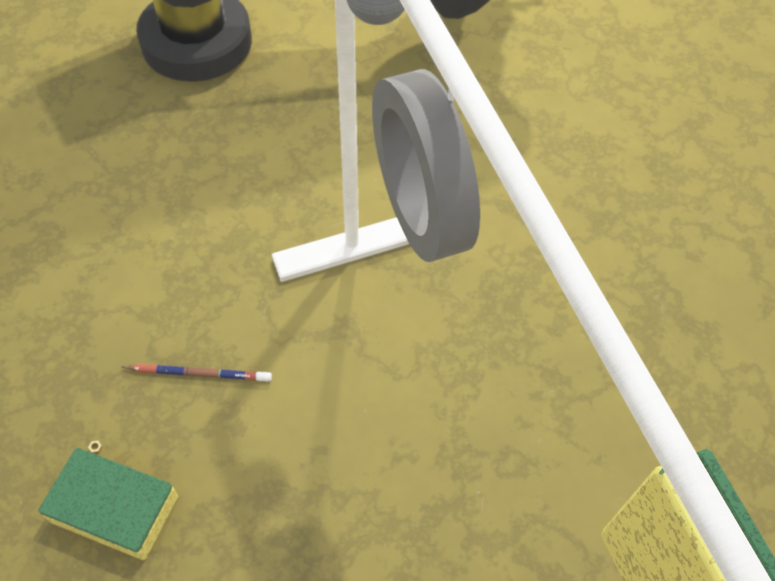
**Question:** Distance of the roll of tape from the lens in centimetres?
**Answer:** 44 centimeters

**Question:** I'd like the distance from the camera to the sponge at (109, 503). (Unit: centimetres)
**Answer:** 69.3 centimeters

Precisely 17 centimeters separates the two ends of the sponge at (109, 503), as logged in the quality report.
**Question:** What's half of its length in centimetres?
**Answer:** 8.5 centimeters

